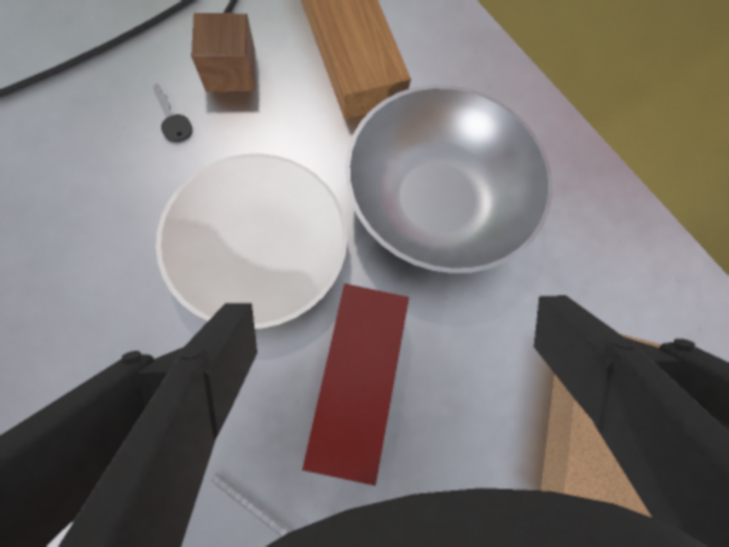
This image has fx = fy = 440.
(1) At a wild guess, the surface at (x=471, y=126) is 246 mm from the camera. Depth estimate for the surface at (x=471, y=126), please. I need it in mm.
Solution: The surface at (x=471, y=126) sits 327 mm from the camera.
